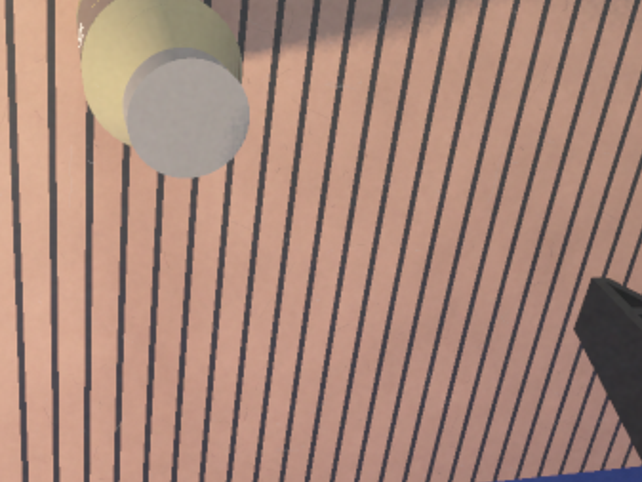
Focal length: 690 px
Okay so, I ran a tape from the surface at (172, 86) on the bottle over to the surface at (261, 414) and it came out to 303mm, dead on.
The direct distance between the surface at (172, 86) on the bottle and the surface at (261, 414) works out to 303mm.
